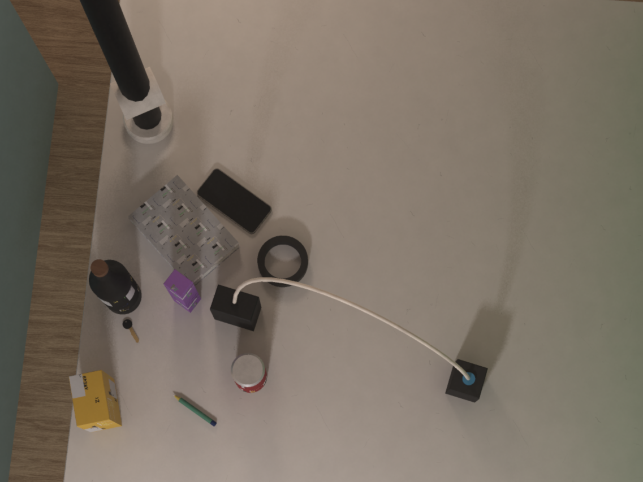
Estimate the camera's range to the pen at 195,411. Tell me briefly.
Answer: Estimated at 2.54 metres.
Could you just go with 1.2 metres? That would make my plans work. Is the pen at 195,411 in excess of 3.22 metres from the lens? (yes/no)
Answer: No.
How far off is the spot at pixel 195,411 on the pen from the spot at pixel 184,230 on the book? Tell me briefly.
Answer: Roughly 0.37 metres in a straight line.
